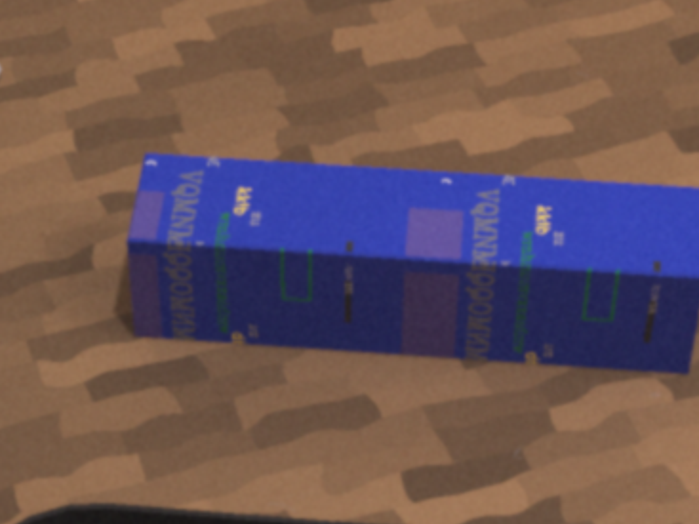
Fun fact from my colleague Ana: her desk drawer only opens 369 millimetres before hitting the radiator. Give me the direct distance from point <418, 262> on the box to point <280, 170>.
Roughly 57 millimetres
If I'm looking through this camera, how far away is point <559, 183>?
Roughly 721 millimetres
